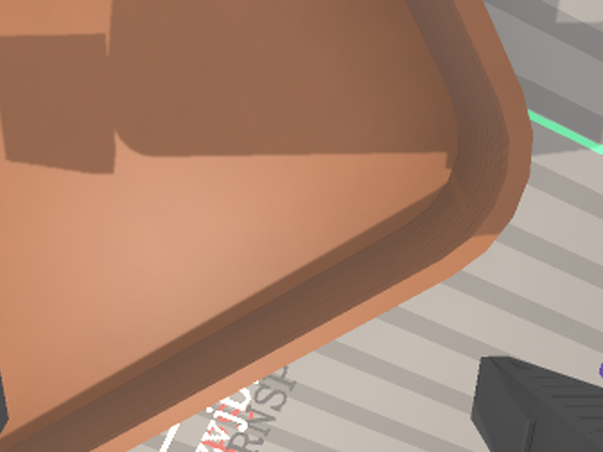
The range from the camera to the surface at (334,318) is 8 inches.
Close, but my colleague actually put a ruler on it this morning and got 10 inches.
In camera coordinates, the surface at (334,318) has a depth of 10 inches.
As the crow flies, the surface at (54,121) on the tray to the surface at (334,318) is 6 inches.
